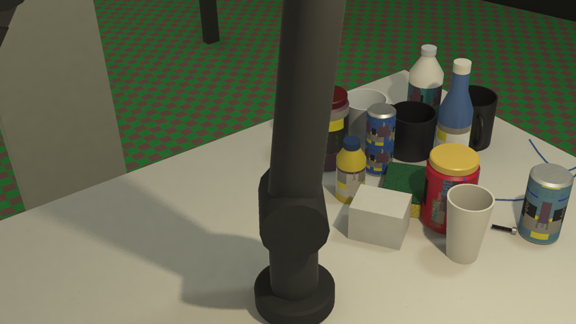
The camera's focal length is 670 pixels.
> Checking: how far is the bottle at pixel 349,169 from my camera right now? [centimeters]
116.6
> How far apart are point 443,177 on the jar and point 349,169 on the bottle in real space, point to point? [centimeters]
17
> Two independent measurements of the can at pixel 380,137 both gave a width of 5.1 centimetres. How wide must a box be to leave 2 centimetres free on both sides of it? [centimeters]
9.1
